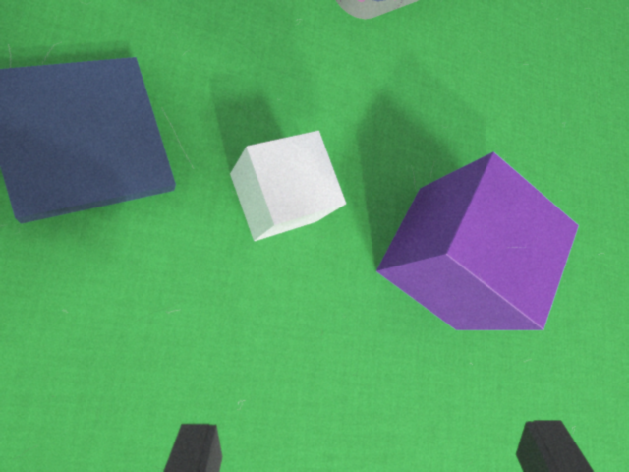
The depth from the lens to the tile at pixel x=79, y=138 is 14.9 centimetres.
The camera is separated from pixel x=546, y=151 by 24.7 centimetres.
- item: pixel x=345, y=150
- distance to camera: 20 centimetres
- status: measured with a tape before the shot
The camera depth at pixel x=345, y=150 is 20 centimetres.
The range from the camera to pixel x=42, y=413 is 13.9 centimetres.
